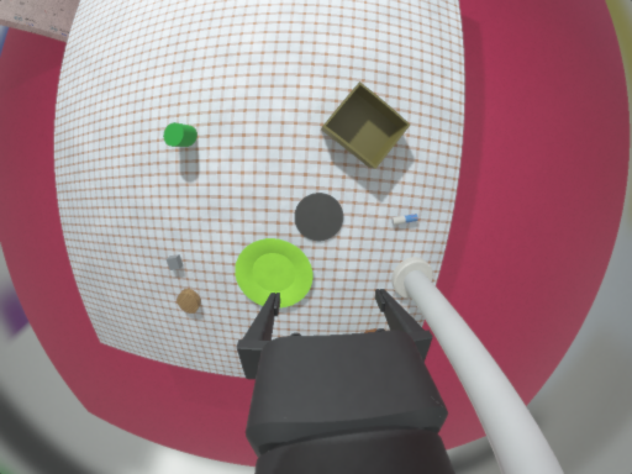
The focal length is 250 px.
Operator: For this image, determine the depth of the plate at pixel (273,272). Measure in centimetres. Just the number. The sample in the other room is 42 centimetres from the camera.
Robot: 47.2
